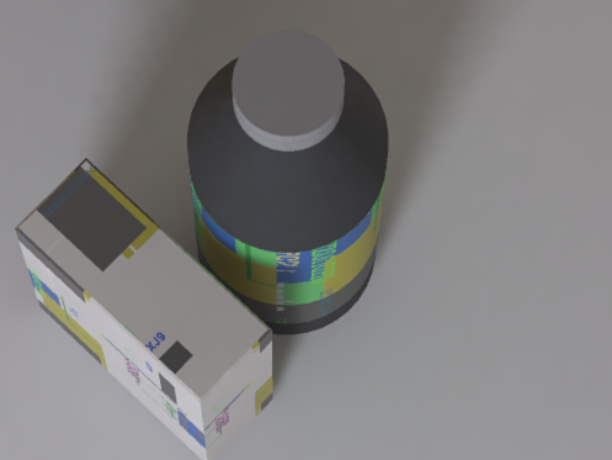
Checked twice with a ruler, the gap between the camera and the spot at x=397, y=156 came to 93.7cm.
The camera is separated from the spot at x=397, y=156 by 93.7cm.
